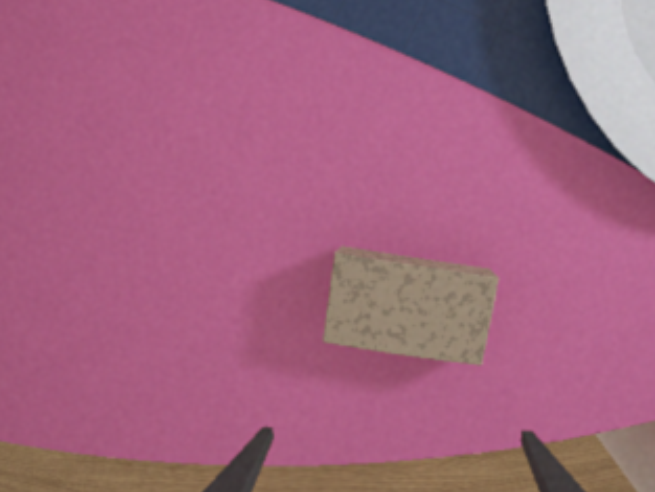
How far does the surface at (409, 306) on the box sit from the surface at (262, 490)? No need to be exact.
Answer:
Straight line: 128 centimeters.
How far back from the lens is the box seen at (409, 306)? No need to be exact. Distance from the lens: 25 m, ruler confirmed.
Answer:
It looks closer to 25 centimeters, so I'd double-check that 25 m.
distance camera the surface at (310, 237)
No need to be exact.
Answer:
It's roughly 28 centimeters from the lens.
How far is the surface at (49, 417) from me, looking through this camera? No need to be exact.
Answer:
It's about 33 centimeters away.
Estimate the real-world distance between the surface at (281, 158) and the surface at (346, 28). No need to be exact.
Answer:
The distance is about 8 centimeters.
